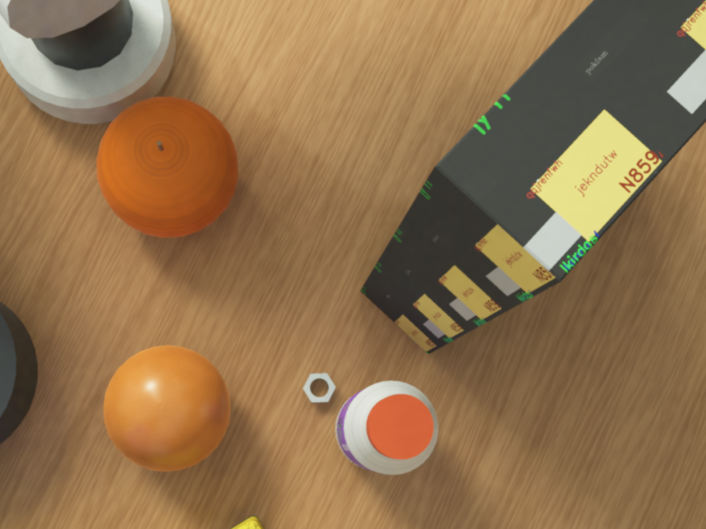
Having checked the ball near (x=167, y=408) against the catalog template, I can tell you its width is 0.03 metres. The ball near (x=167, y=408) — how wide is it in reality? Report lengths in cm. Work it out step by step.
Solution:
Physical size ≈ 3.0 cm (from the question)
So the width is 3.0 cm.
